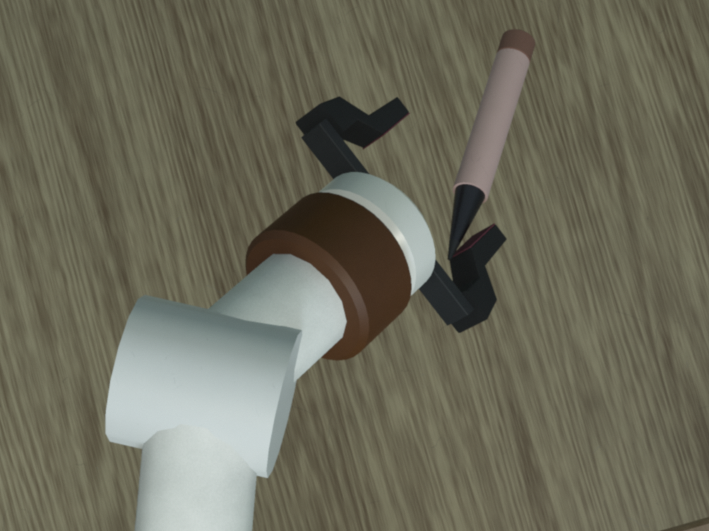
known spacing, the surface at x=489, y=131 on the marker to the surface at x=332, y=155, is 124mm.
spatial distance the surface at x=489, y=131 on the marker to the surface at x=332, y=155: 124mm
